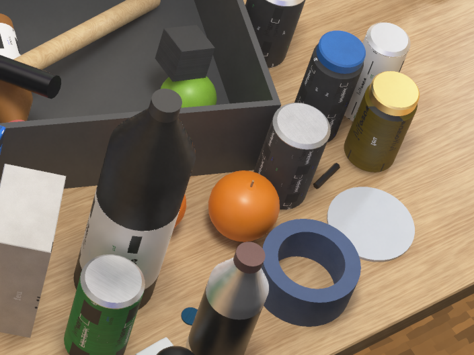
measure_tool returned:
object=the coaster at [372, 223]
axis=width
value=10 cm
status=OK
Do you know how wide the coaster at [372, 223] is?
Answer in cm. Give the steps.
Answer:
Actual size ≈ 10.0 cm, as given
No estimate is needed, so the answer is 10.0 cm.
